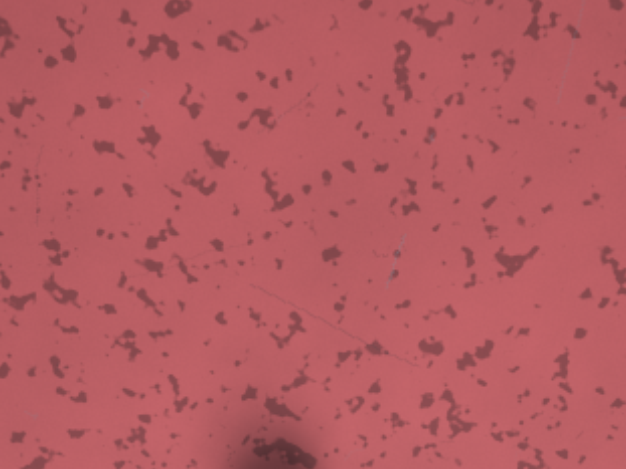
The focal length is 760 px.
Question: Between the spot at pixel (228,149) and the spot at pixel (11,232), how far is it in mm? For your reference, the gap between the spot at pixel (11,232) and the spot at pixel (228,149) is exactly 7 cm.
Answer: 70 mm

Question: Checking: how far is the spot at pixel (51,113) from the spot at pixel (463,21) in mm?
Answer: 119 mm

